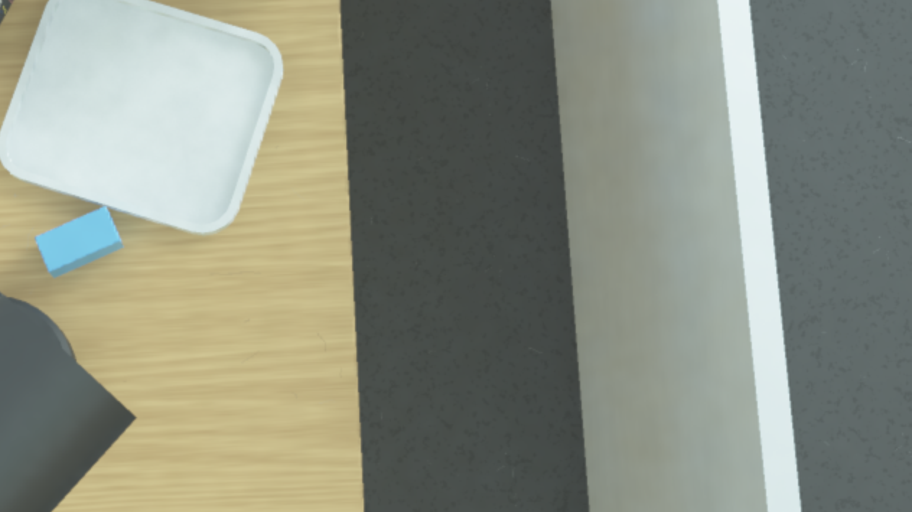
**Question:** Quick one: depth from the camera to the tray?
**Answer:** 1.62 m.

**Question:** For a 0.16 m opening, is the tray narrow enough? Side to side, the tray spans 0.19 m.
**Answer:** No.

